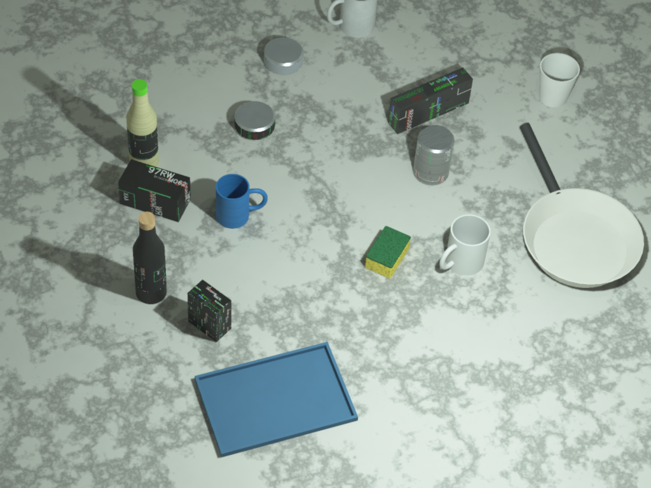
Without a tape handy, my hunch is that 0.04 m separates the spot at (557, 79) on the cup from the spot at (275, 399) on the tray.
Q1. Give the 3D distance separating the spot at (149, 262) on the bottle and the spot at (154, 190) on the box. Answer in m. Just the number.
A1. 0.23

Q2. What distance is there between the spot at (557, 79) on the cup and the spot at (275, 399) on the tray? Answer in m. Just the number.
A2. 1

